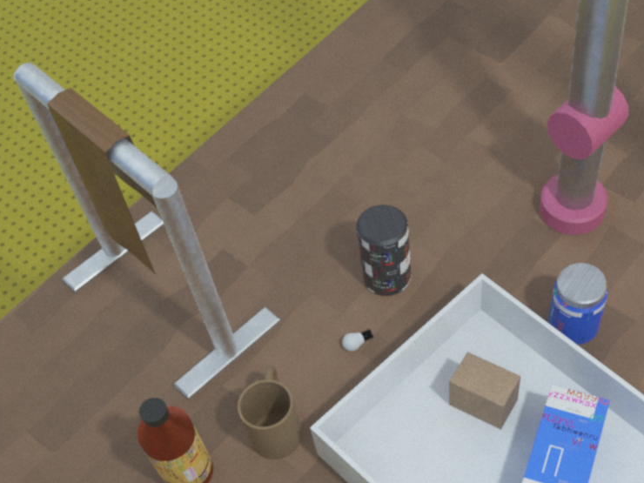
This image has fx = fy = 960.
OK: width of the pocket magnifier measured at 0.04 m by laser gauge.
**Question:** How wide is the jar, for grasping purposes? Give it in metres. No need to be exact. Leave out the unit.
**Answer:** 0.06

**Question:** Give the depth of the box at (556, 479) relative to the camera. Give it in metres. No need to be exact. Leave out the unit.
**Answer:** 1.08

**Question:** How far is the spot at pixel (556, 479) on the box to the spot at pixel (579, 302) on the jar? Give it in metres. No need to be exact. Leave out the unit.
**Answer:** 0.22

